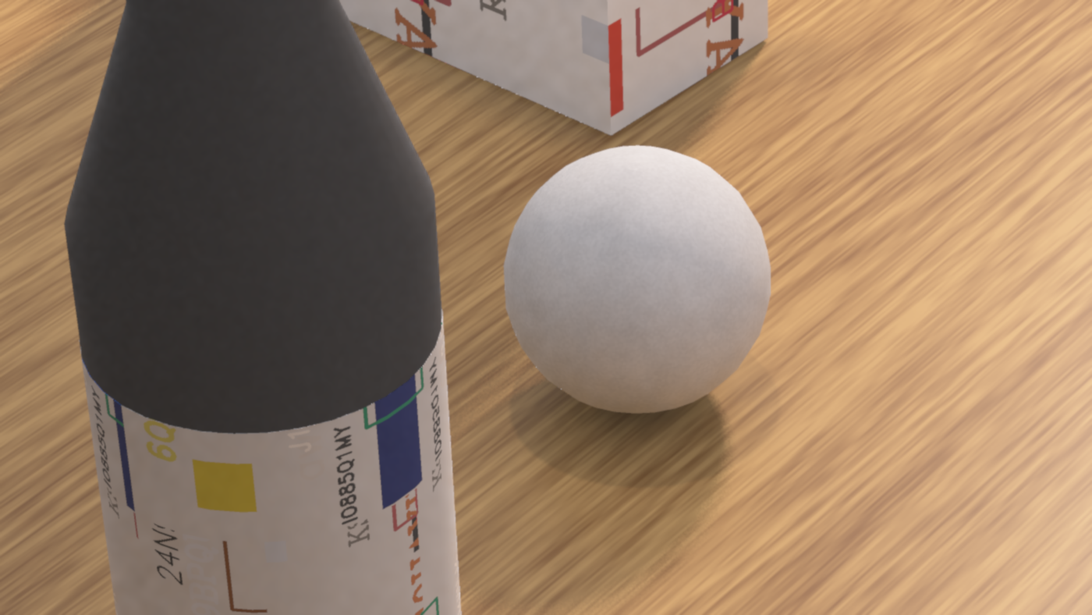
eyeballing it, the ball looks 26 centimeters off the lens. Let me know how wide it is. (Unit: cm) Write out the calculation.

Depth ~ 72.5 cm
Opposite edges: (505, 279), (770, 279)
Apparent span = 770 - 505 = 265 px
Focal length ~ 3460 px
Real span = depth * apparent span / focal length = 72.5 * 265 / 3460 = 5.6 cm
